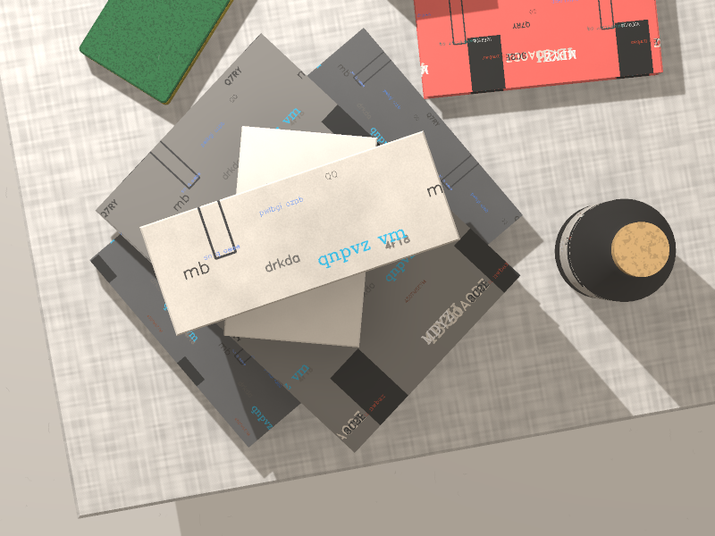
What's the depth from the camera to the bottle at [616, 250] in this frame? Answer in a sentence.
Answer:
The bottle at [616, 250] has a depth from the camera of 1.42 m.
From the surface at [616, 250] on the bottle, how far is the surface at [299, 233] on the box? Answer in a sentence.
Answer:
The segment joining the surface at [616, 250] on the bottle and the surface at [299, 233] on the box has a length of 0.19 m.
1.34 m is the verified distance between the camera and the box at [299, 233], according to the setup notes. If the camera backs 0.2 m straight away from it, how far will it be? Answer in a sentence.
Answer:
Going by the figure you gave, it's 1.54 m.
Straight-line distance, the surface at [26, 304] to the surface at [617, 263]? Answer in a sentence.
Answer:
The vector from the surface at [26, 304] to the surface at [617, 263] has a length of 0.93 m.
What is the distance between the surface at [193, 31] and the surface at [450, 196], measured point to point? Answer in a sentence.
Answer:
The Euclidean distance from the surface at [193, 31] to the surface at [450, 196] measures 0.19 m.
